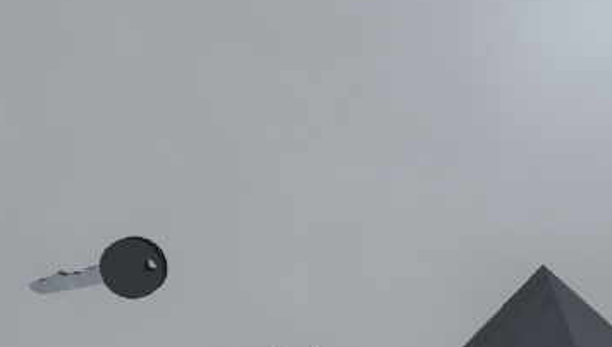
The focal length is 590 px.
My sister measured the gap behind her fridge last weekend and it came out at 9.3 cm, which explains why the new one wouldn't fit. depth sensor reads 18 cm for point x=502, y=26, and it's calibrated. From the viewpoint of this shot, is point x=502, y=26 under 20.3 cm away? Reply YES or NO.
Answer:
YES
